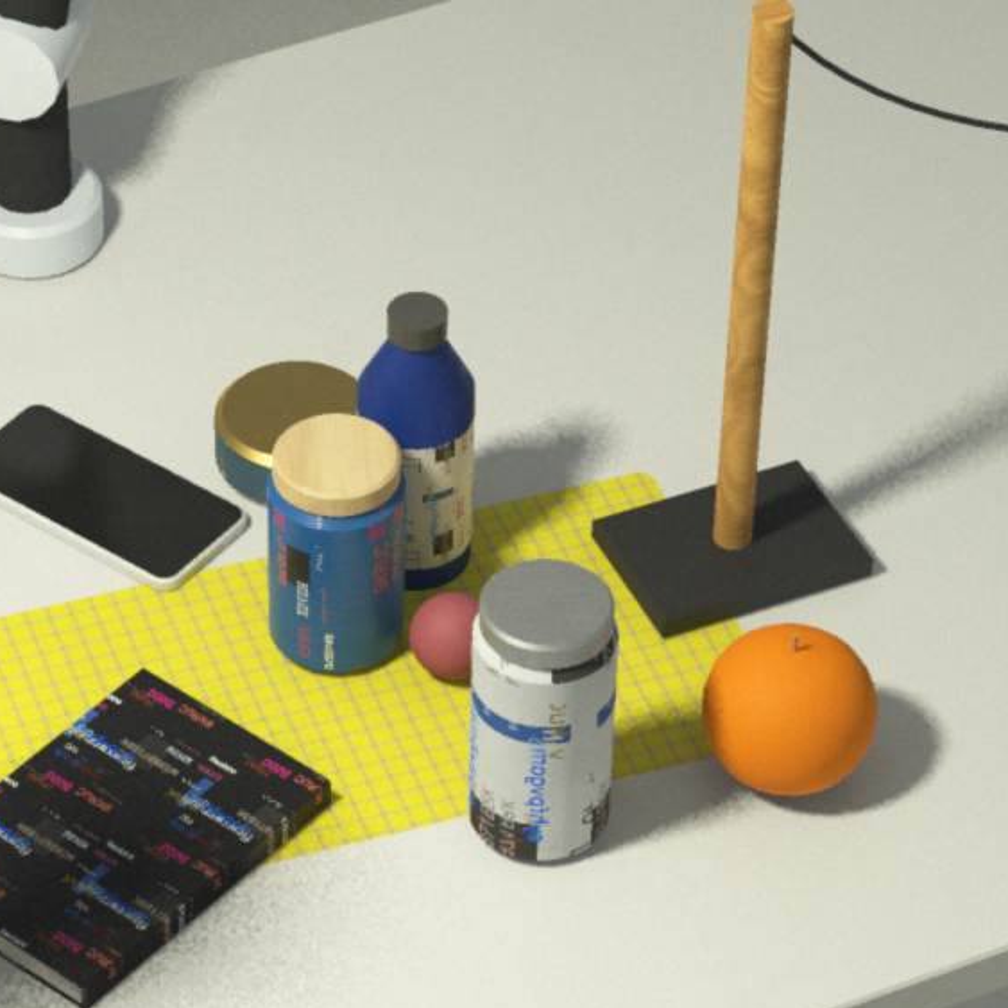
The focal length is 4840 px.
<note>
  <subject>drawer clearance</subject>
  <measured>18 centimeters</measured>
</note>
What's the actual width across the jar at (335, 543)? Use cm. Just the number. 7
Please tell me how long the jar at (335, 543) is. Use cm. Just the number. 13
